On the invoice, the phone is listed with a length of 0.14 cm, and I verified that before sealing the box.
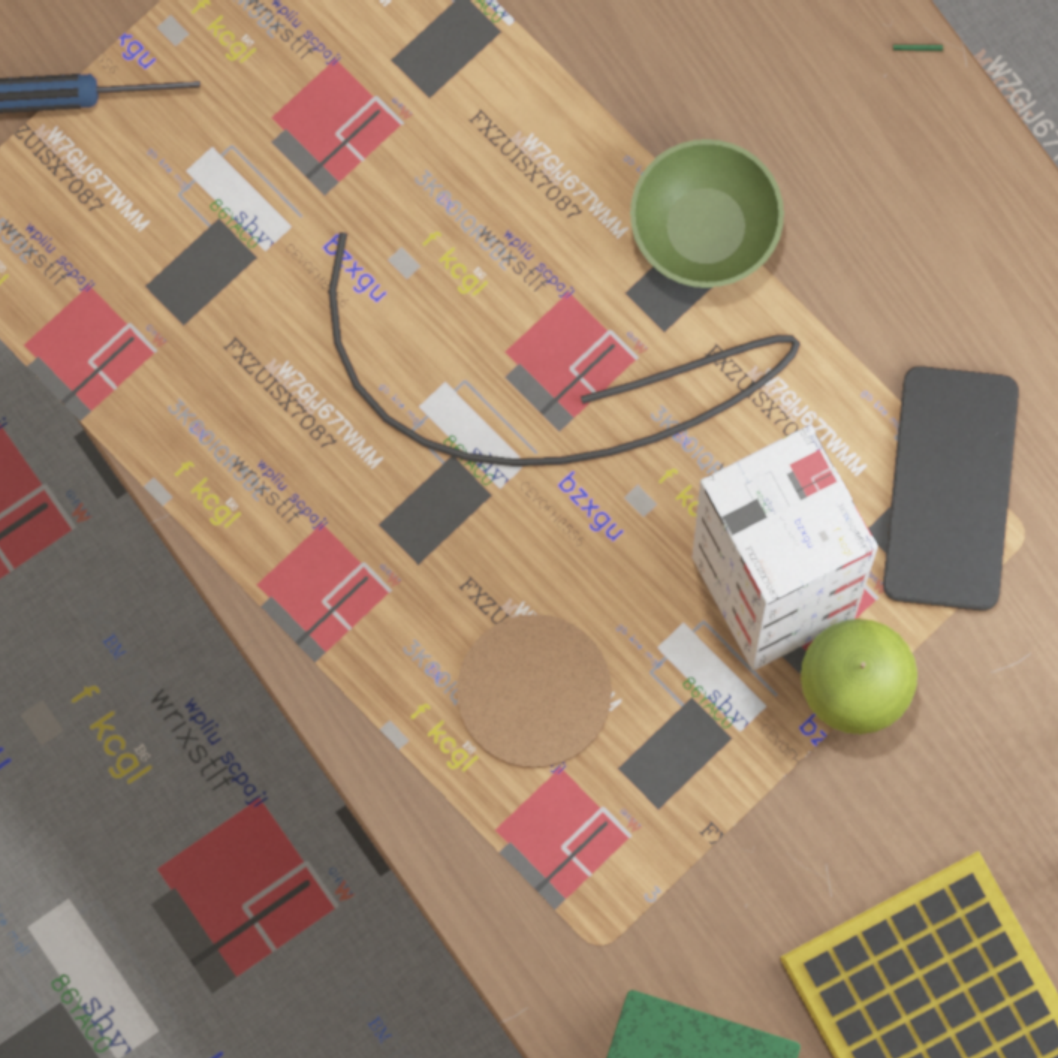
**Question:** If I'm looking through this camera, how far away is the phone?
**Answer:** 2.46 metres.

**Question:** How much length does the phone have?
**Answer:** It looks closer to 0.14 metres, so I'd double-check that 0.14 cm.

